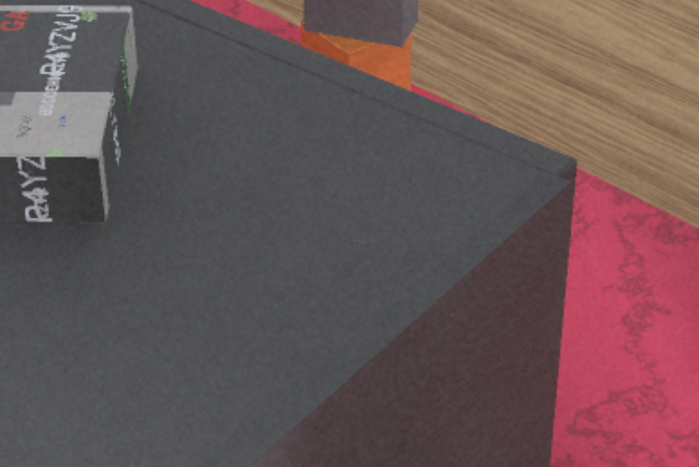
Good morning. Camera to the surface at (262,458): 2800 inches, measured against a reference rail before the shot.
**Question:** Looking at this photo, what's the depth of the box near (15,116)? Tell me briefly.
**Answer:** It's about 23.8 inches away.

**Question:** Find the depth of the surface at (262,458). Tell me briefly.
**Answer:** Roughly 20.3 inches. The 2800 inches figure must have the wrong number or unit.

